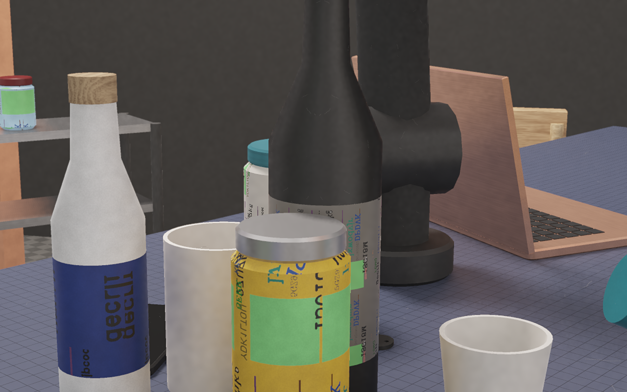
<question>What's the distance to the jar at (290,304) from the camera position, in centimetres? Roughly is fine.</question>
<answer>56cm</answer>
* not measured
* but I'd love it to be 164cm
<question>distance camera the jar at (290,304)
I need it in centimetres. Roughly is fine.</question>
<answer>56cm</answer>
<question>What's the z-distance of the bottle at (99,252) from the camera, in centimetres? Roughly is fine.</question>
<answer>61cm</answer>
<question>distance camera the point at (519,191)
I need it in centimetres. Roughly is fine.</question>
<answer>101cm</answer>
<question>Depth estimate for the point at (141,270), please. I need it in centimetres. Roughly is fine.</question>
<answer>63cm</answer>
